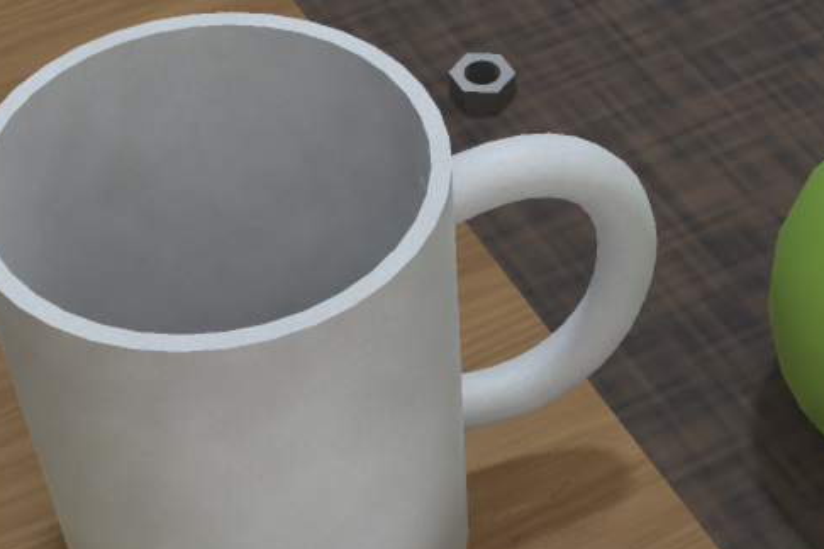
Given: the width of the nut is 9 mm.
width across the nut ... 9 mm.
